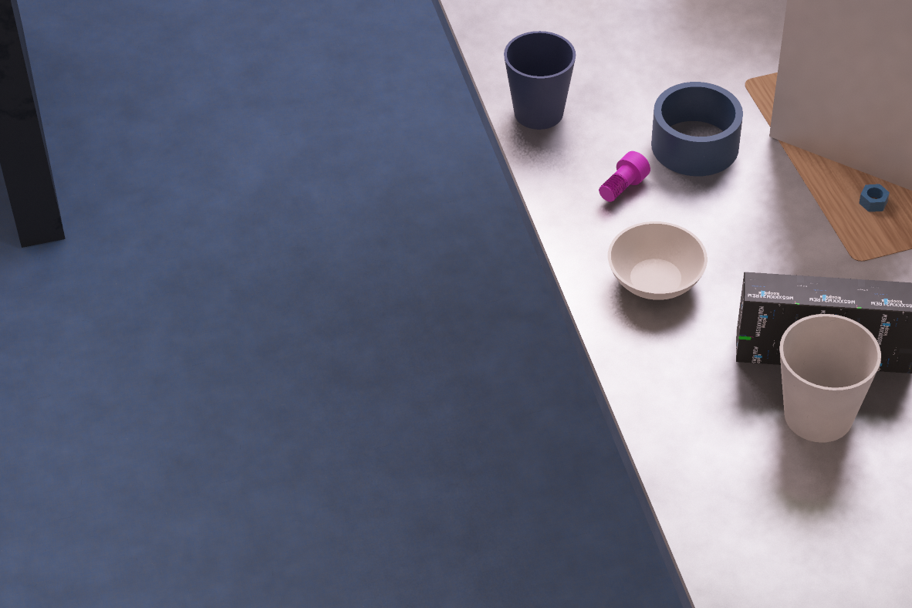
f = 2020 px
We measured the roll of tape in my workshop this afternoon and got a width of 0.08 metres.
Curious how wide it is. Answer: 0.08 metres.
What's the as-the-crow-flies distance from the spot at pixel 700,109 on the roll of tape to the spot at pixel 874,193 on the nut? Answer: ~0.19 metres.
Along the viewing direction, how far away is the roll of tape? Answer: ~1.92 metres.
